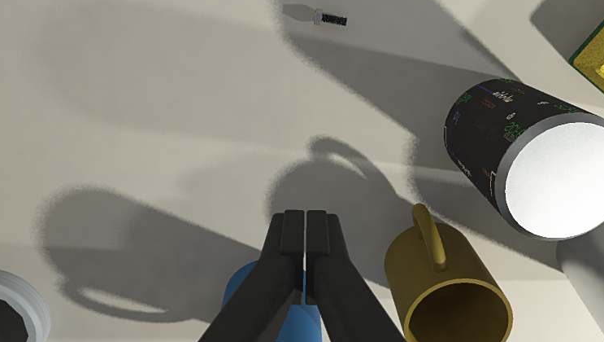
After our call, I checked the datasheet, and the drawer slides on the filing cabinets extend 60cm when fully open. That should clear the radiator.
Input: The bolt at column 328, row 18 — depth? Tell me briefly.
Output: Maybe 33.6cm.
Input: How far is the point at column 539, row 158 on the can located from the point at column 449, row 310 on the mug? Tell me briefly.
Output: 17.9cm
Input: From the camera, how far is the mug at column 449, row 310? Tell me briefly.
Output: 39.7cm, roughly.
